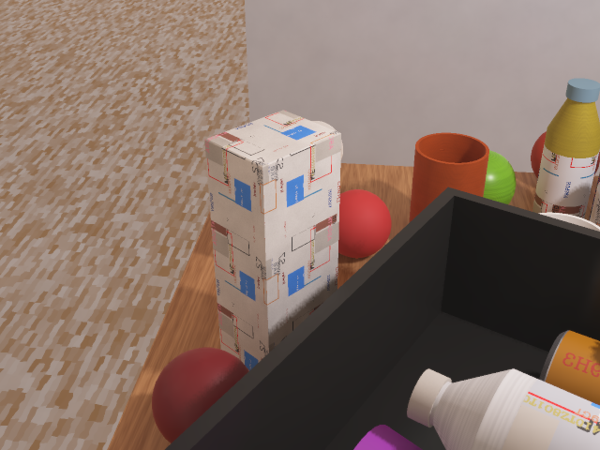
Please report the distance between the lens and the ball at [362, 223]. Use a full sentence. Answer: The range from the camera to the ball at [362, 223] is 69 cm.
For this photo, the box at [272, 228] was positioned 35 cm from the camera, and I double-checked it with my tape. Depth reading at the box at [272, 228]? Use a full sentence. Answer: The box at [272, 228] is at a depth of 35 cm.
